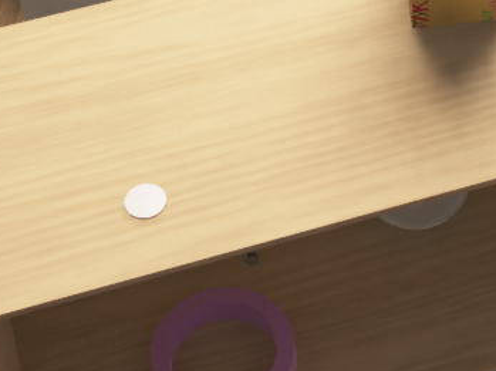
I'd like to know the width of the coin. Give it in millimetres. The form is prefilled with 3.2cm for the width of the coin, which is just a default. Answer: roughly 23 mm
